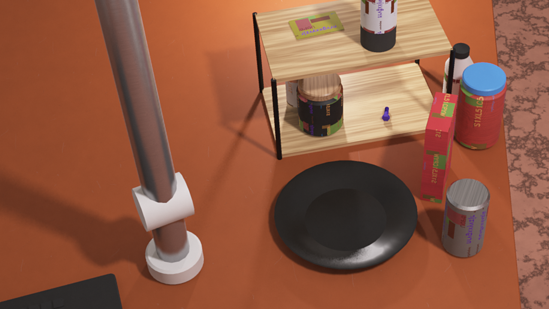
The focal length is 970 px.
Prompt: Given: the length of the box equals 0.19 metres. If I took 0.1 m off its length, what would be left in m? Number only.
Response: 0.09

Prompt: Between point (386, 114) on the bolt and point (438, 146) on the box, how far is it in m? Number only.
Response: 0.24

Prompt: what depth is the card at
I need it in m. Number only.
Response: 1.69

